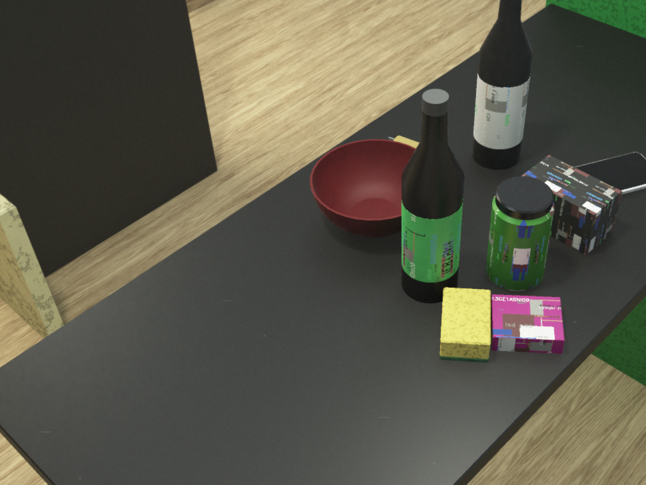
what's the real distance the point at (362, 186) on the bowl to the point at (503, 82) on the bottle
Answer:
256 mm
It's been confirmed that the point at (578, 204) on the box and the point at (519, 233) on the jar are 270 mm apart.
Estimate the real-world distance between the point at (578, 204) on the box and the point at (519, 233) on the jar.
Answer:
270 mm
